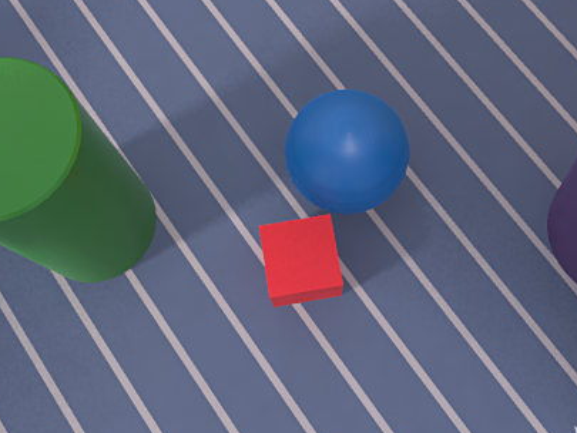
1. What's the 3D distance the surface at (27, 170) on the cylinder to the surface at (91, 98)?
10 cm
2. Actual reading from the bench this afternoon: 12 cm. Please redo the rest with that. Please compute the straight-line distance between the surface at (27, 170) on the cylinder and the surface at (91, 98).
12 cm
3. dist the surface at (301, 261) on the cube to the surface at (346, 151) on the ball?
4.4 cm
